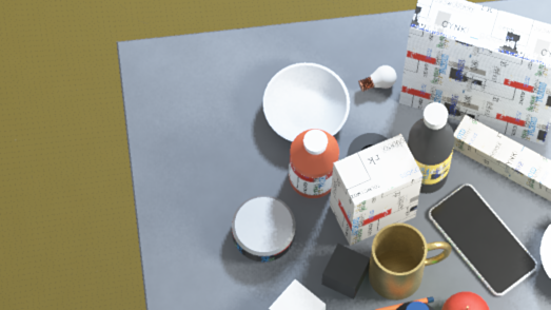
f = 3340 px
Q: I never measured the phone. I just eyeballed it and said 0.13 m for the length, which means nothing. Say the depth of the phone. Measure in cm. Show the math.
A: Real size ~ 15.0 cm
Opposite edges: (446, 197), (518, 282)
Apparent size = sqrt((518 - 446)**2 + (282 - 197)**2) = 111 px
Distance = focal length * real size / apparent size = 3340 * 15.0 / 111 = 451.4 cm
